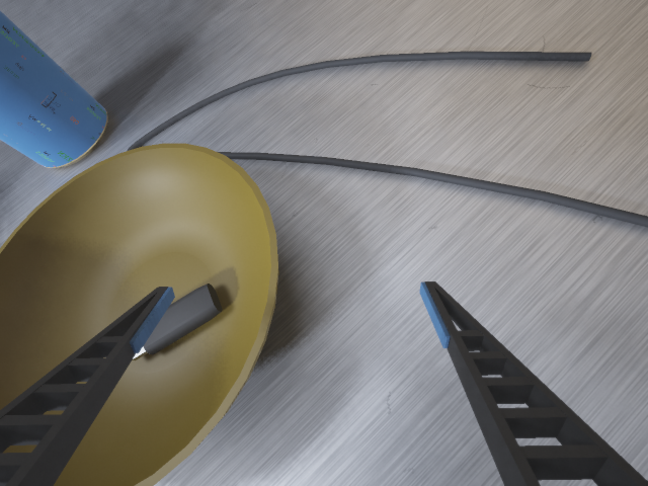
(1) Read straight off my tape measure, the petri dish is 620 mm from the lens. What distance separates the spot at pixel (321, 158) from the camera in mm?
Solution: I'd estimate 190 mm.
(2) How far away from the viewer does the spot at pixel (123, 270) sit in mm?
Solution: It's 191 mm away.
